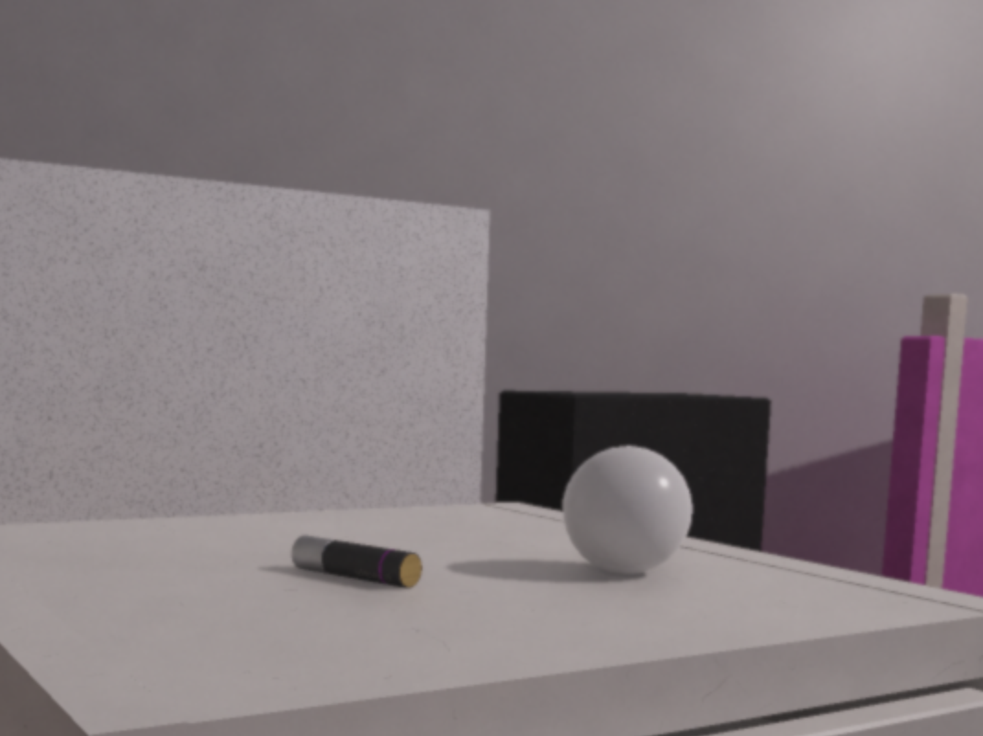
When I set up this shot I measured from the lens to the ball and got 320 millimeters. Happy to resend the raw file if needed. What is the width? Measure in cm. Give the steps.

Distance from the camera ≈ 32.0 cm (as stated)
Opposite edges: (581, 555), (671, 466)
Size in pixels = √((671 − 581)² + (555 − 466)²) = 127 px
Focal length ≈ 1210 px
True size = distance from the camera × size in pixels / focal length = 32.0 × 127 / 1210 = 3.4 cm
